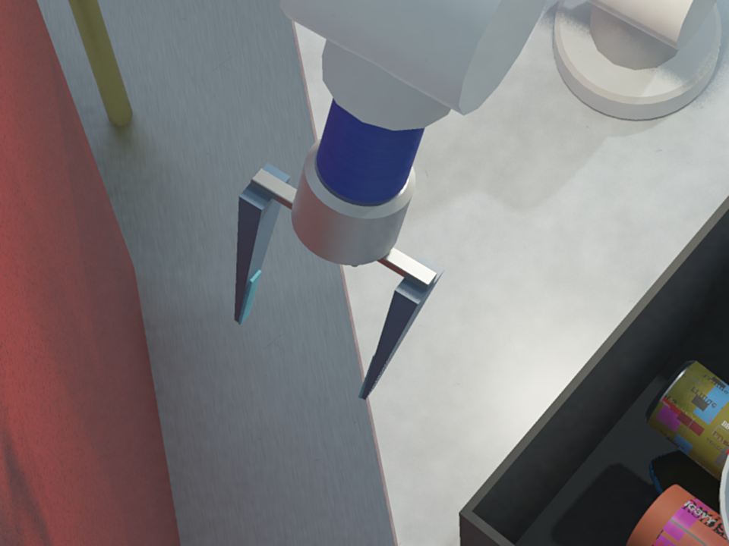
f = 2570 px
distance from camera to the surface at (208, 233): 2.78 m
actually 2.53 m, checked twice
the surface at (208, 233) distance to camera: 2.53 m
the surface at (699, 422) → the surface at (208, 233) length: 1.08 m
